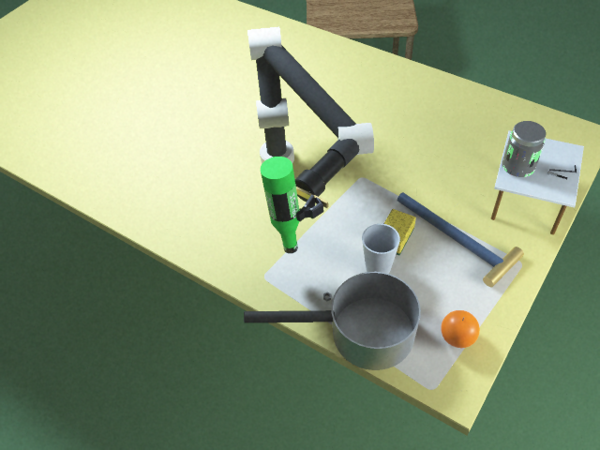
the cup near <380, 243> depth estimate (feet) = 4.5
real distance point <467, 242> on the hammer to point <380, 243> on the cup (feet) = 0.6
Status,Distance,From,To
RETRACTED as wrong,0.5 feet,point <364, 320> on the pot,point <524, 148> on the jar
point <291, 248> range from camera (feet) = 4.3
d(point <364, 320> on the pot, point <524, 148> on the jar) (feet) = 1.6
